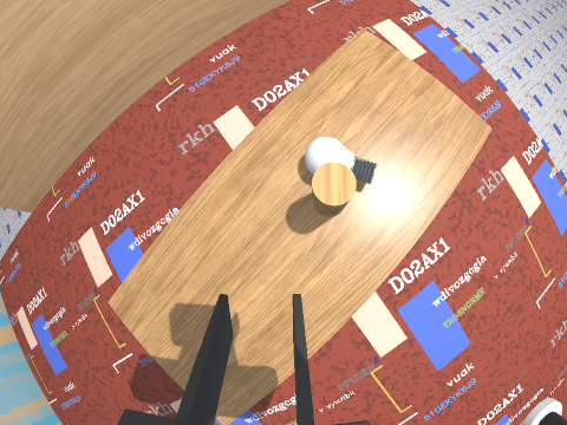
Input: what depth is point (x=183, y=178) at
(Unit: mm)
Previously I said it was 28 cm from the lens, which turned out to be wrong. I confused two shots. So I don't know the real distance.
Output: 337 mm
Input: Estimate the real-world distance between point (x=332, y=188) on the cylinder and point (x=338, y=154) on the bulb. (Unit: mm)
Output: 63 mm
